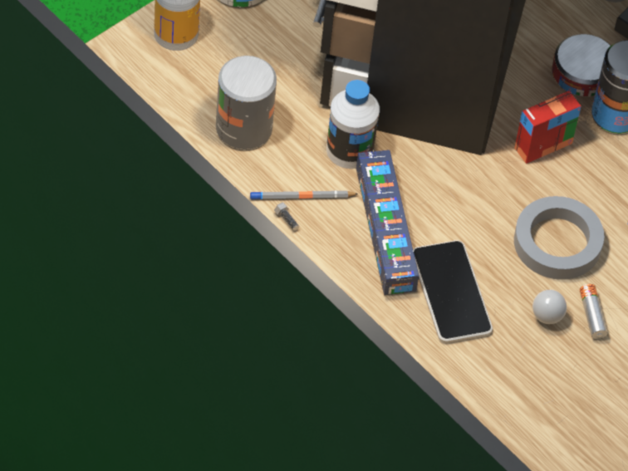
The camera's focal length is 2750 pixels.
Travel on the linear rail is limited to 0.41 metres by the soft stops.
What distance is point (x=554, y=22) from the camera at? About 3.71 metres
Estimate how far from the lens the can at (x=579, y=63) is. About 3.63 metres
